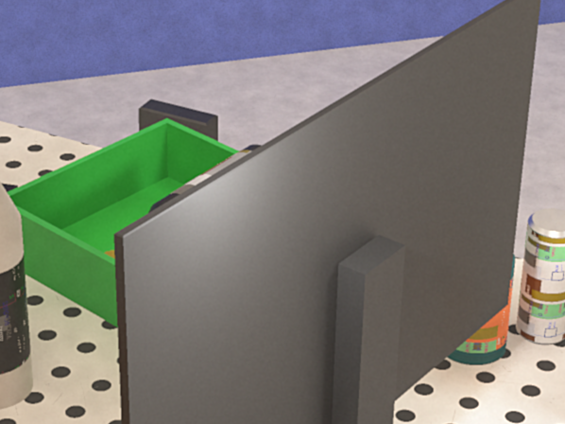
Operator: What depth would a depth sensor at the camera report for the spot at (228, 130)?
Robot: 4 m
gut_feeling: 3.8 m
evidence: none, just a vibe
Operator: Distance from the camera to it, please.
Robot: 4 m
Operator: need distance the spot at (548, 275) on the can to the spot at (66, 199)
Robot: 0.55 m
